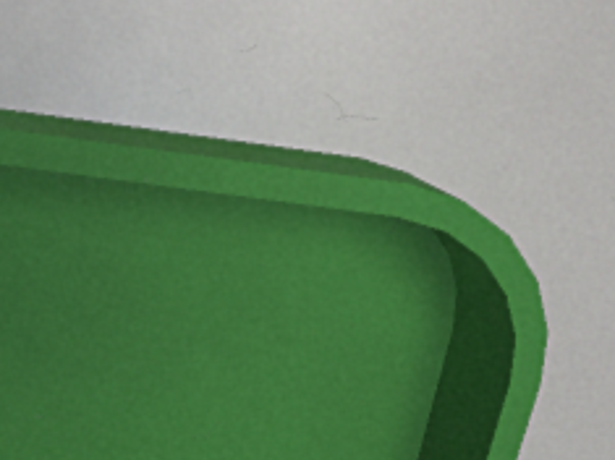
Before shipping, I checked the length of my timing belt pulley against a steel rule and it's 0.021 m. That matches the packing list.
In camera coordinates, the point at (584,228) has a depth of 0.158 m.
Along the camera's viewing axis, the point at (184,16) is 0.135 m out.
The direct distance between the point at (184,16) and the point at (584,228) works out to 0.087 m.
